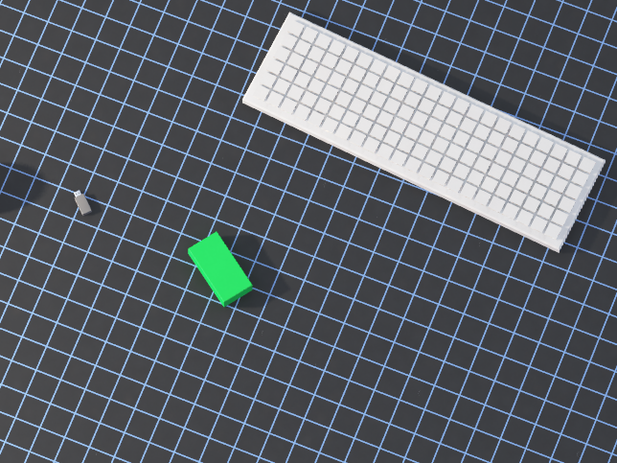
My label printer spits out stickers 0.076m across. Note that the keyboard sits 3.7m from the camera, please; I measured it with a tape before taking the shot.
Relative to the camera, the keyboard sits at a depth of 3.7m.
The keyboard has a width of 0.1m.
